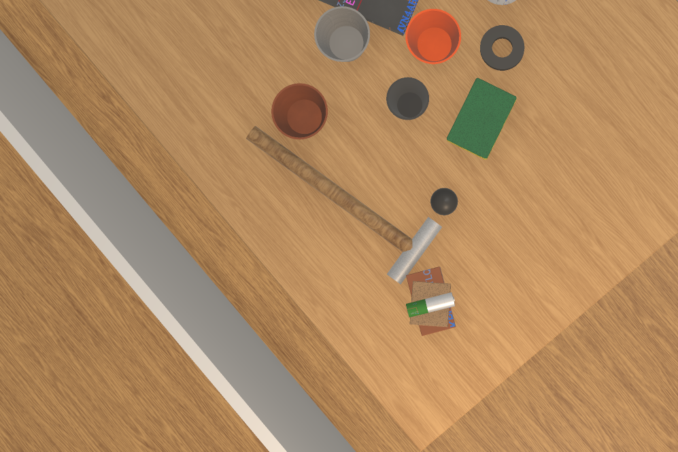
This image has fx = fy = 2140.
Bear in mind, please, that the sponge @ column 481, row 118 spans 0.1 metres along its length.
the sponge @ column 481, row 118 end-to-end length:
0.1 metres
